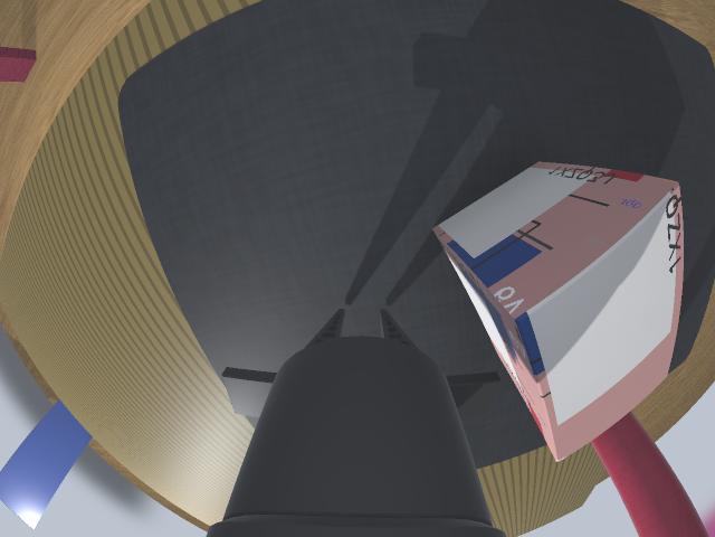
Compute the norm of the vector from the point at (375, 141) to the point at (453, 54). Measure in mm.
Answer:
68
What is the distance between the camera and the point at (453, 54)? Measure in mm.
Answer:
115
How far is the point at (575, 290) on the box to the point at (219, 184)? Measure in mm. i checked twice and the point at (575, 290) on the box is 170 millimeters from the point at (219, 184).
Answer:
170
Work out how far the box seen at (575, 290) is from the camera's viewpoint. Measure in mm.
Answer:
58
